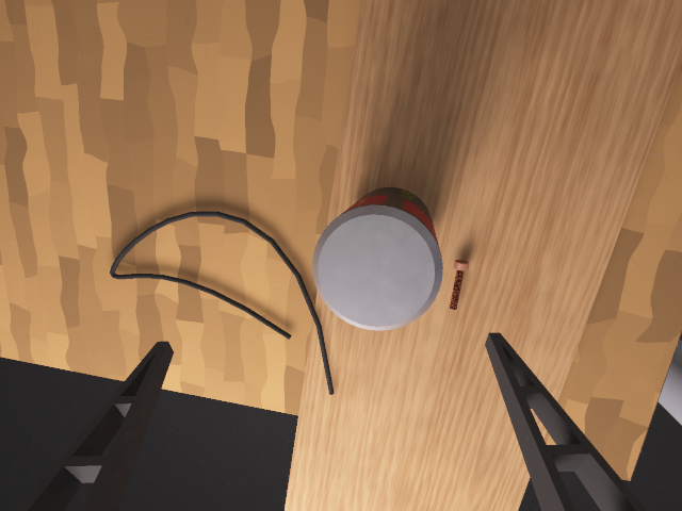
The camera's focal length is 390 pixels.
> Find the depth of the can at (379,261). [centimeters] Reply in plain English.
The can at (379,261) sits about 19 cm away.
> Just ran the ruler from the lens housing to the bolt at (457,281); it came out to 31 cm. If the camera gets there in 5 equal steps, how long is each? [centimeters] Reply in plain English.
That comes to 6.2 cm.
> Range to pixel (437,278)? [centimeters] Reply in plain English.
The depth is 19.5 cm.
